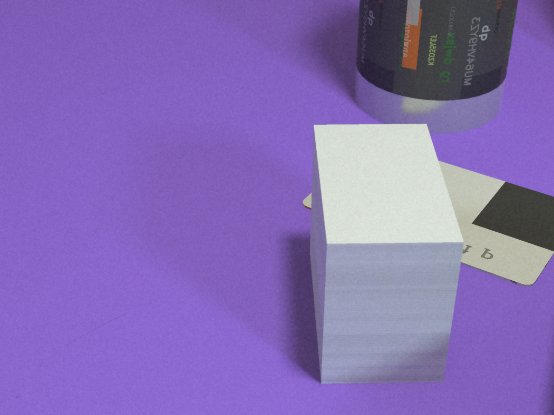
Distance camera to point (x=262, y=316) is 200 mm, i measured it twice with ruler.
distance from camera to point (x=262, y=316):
200 mm
